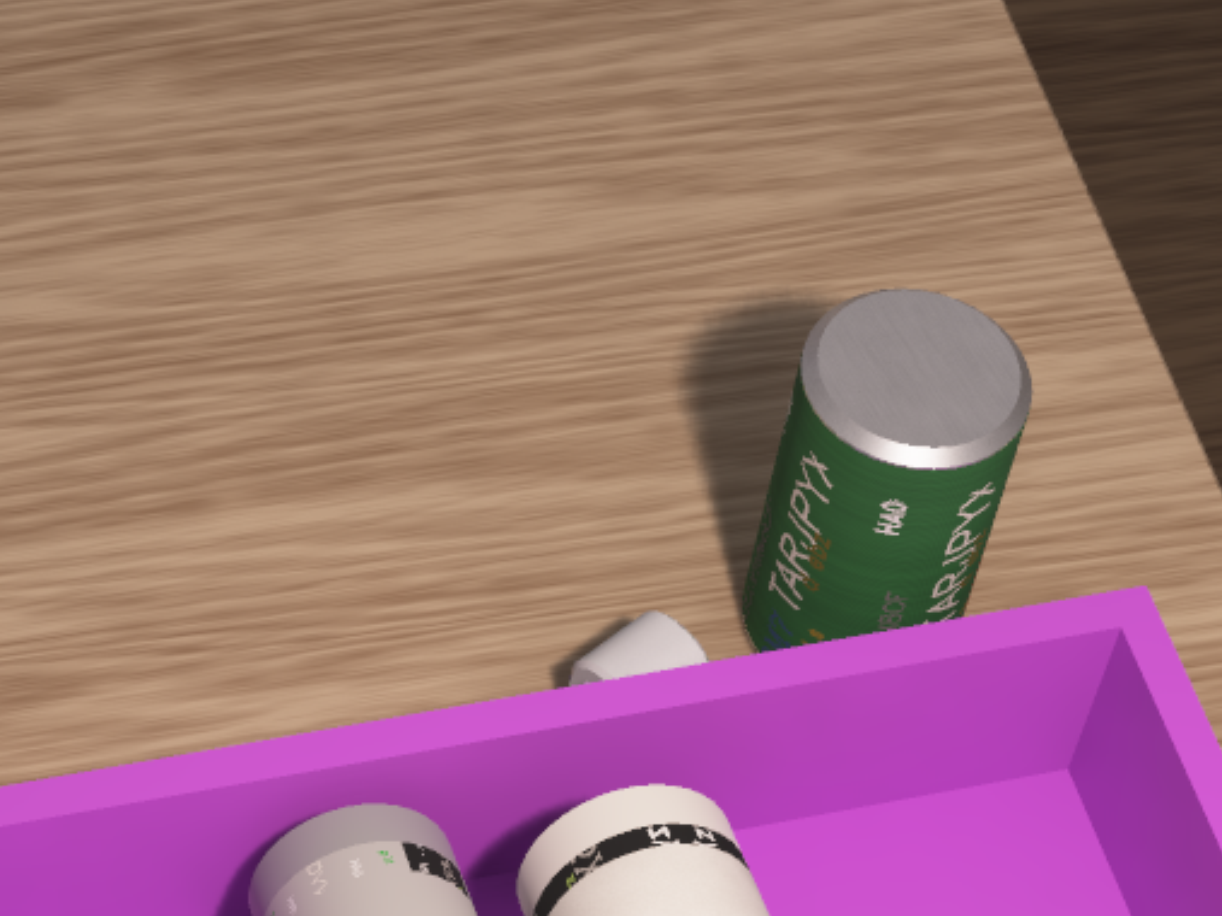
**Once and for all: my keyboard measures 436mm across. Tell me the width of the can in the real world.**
64mm or so.

